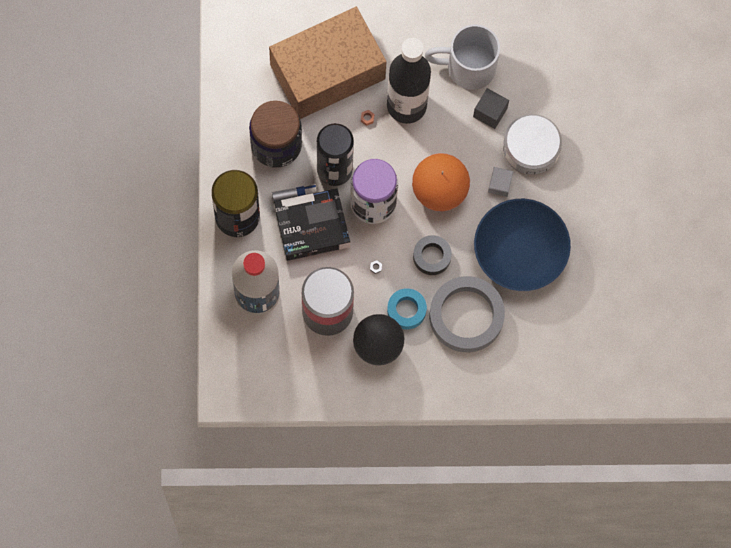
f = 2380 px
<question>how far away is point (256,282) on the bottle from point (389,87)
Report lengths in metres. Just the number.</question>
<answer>0.36</answer>
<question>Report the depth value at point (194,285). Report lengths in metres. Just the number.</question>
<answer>4.16</answer>
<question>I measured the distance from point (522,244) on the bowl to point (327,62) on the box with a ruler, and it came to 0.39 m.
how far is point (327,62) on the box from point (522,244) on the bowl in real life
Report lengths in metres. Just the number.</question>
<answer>0.39</answer>
